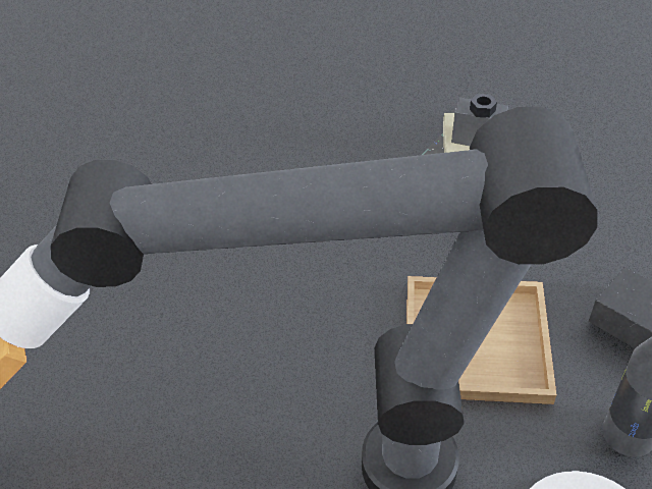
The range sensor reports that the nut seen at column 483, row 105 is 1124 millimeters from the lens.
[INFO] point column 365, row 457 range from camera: 863 millimeters
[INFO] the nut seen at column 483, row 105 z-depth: 1124 millimeters
